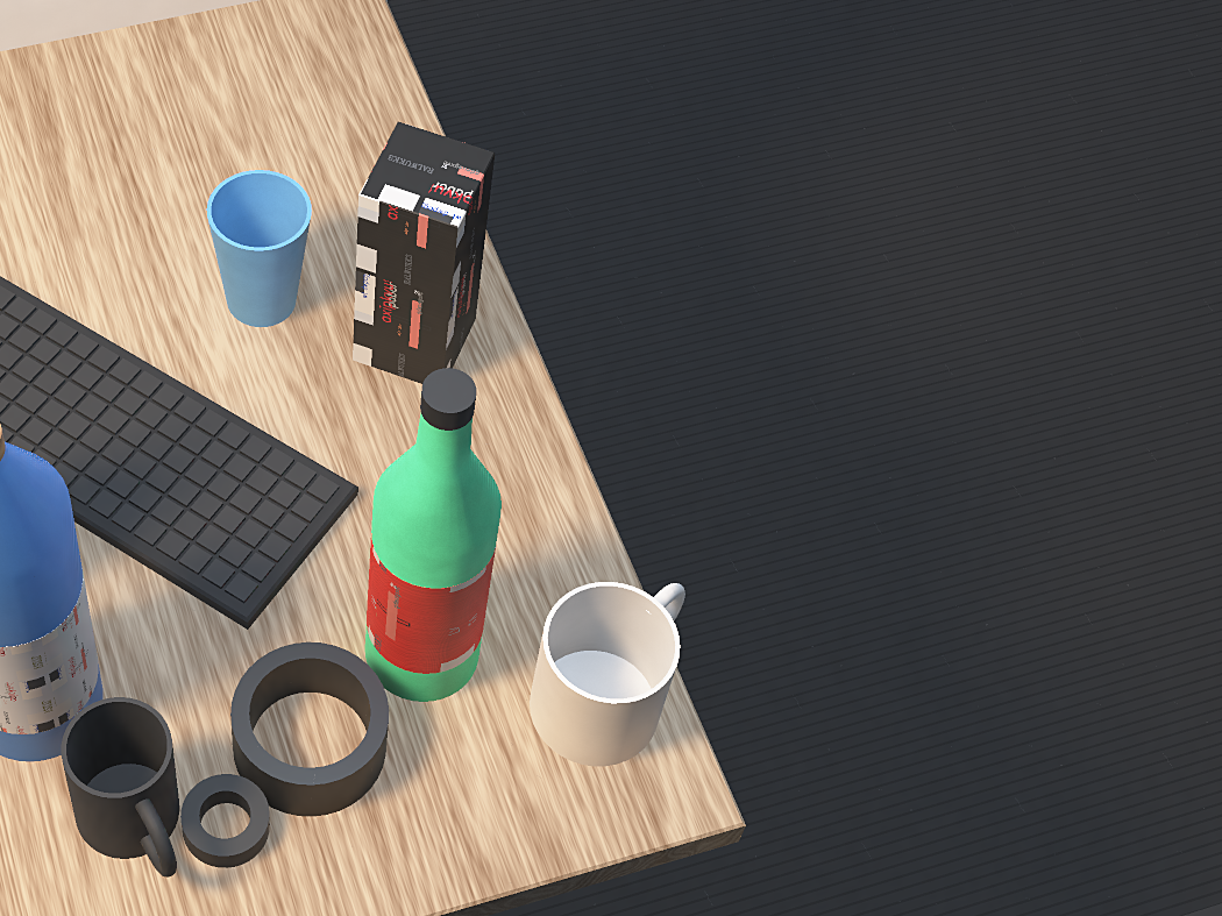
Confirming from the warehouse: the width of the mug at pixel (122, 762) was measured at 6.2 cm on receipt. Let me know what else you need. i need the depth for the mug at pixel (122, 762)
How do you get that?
Real span = 6.2 cm (your figure)
Edge pixels: (70, 795), (175, 783)
Span in the image = √((175 − 70)² + (795 − 783)²) = 106 px
Focal length ≈ 2100 px
Distance from the camera = focal length × real span / span in the image = 2100 × 6.2 / 106 = 122.8 cm
